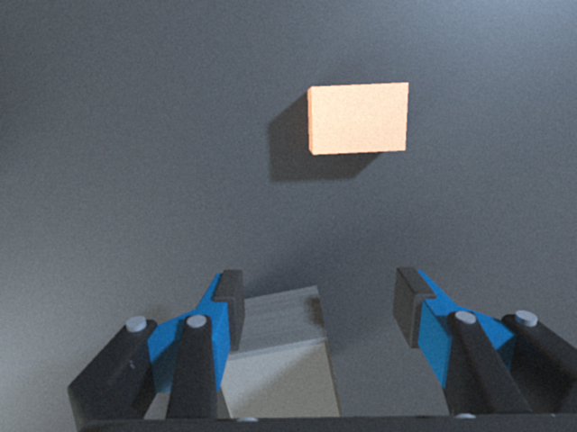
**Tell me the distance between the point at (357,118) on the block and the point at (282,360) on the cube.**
Straight line: 92 millimeters.

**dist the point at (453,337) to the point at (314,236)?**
About 84 millimeters apart.

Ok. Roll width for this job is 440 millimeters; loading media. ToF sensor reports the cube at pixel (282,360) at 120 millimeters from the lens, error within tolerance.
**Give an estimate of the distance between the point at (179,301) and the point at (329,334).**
I get 69 millimeters.

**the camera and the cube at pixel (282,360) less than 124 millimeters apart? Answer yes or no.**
Yes.

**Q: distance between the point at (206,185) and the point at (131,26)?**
62 millimeters

